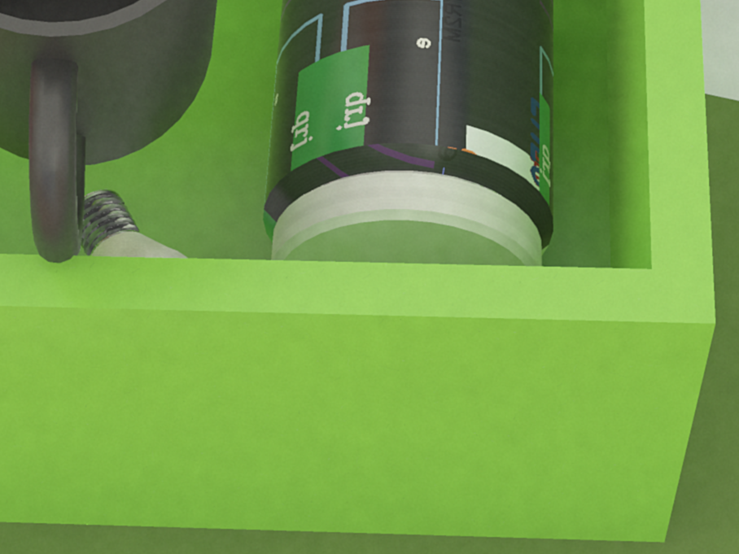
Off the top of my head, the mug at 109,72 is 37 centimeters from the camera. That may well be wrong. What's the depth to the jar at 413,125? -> 51.3 centimeters
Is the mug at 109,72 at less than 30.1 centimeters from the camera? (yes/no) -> No
